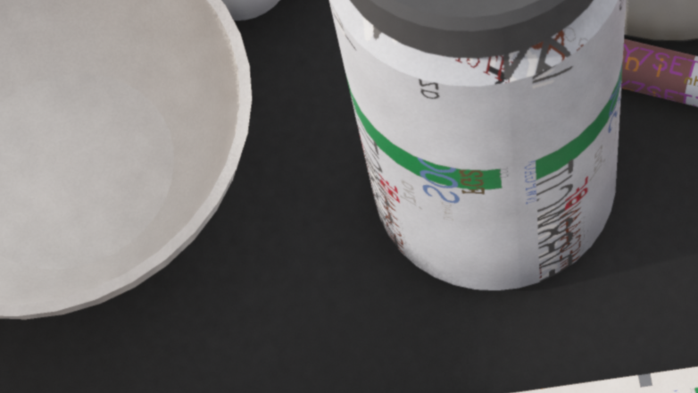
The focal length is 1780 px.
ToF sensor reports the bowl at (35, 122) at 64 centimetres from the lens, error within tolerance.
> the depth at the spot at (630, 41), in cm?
The depth is 62 centimetres.
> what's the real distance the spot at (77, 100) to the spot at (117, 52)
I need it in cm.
2 centimetres
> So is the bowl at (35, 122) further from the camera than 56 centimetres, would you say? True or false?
true
